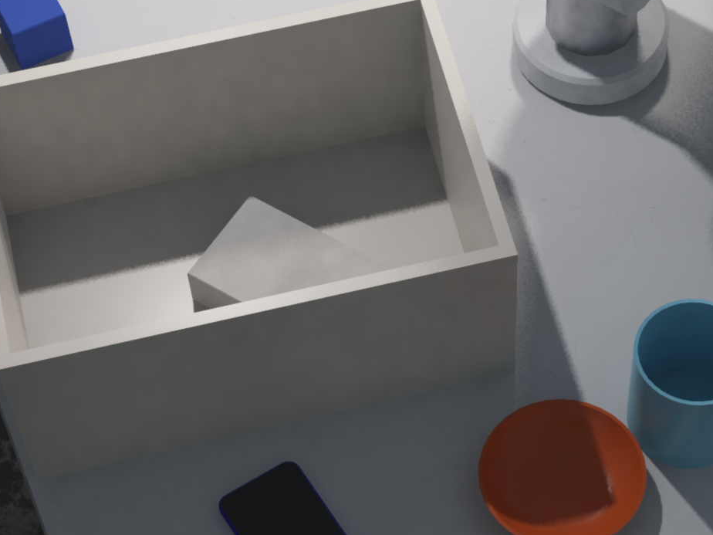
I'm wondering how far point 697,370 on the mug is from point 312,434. roughly 31 cm
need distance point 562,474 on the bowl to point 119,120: roughly 45 cm
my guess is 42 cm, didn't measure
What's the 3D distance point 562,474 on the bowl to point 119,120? roughly 45 cm
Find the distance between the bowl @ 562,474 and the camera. roughly 168 cm
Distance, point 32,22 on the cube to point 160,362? roughly 42 cm
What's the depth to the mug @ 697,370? roughly 172 cm
